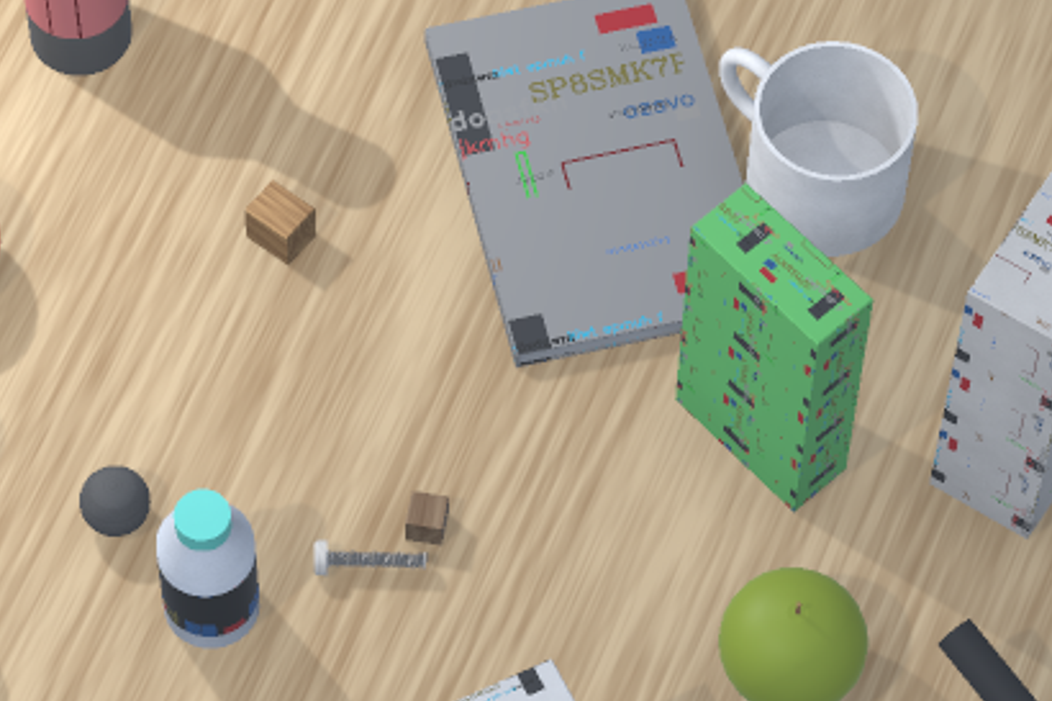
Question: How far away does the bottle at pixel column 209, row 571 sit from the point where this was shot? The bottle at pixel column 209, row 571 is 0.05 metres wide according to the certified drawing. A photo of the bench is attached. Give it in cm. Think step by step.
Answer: Physical size ~ 5.0 cm (as stated)
Endpoints: (159, 574), (256, 562)
Size in pixels = sqrt((256 - 159)**2 + (574 - 562)**2) = 98 px
Focal length ~ 4570 px
Depth = focal length * physical size / size in pixels = 4570 * 5.0 / 98 = 233.2 cm
